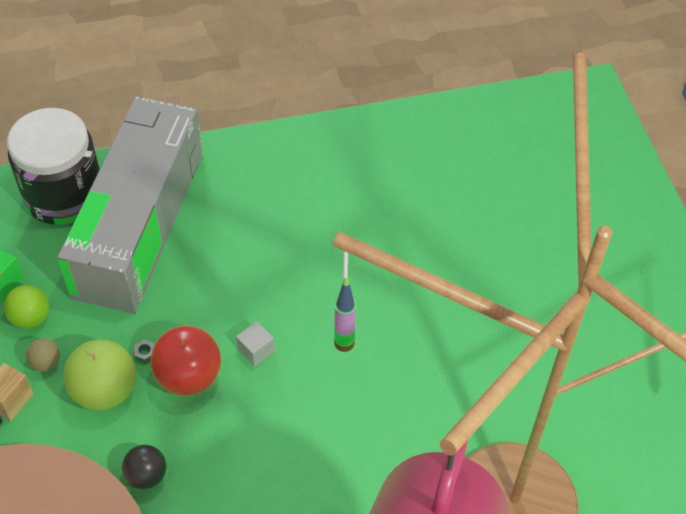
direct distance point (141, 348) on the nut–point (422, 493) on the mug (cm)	49.1
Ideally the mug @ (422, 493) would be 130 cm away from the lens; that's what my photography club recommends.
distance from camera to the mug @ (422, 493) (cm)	70.6
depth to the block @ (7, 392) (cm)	106.1
